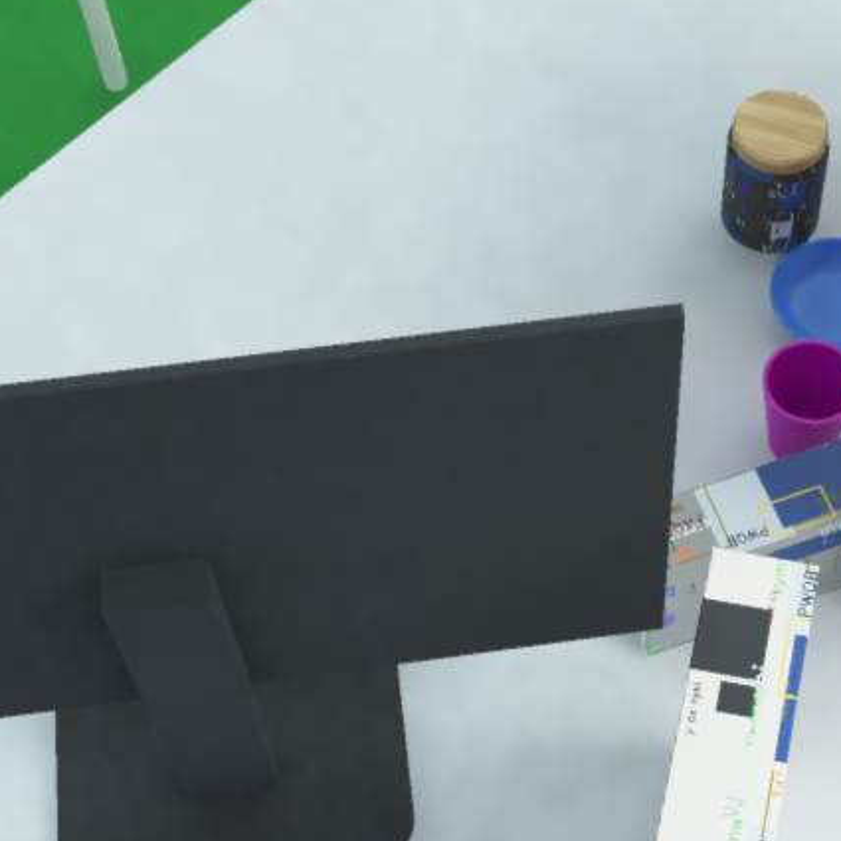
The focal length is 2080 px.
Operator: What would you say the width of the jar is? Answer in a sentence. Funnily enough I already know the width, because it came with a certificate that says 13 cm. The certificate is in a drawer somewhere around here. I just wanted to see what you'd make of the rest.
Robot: Measured across, the jar comes to 13 cm.
